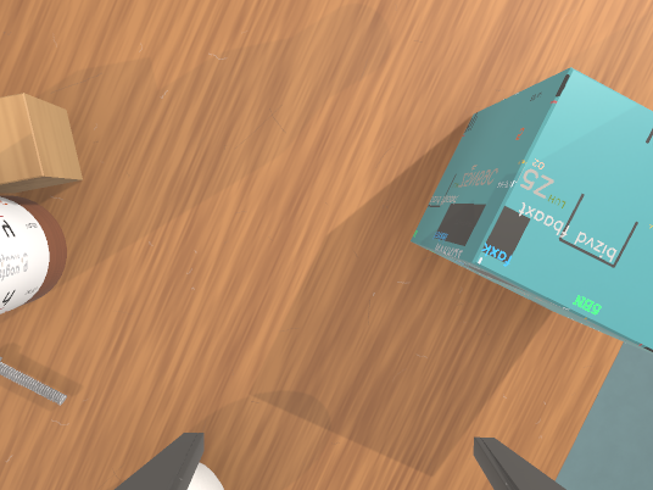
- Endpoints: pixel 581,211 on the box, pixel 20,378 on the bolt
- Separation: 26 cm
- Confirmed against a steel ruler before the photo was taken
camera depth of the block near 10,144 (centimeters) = 17.9
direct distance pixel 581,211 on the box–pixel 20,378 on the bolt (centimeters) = 26
